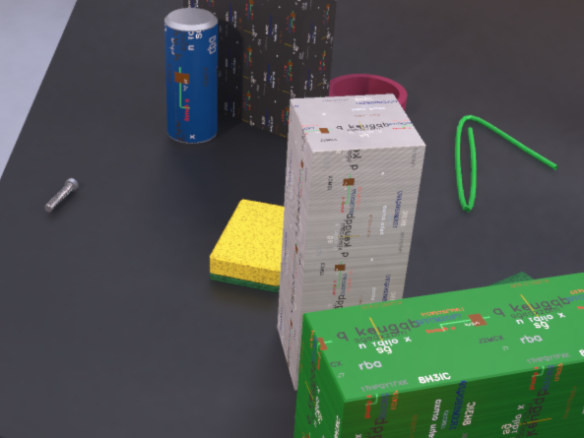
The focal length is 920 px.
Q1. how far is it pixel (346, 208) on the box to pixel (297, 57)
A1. Somewhere around 37.6 centimetres.

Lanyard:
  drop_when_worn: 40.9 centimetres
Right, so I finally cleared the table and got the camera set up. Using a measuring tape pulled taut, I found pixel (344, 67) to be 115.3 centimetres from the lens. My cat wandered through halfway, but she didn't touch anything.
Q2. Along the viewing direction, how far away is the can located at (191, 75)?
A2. 92.5 centimetres.

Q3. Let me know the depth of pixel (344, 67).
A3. That's 115.3 centimetres.

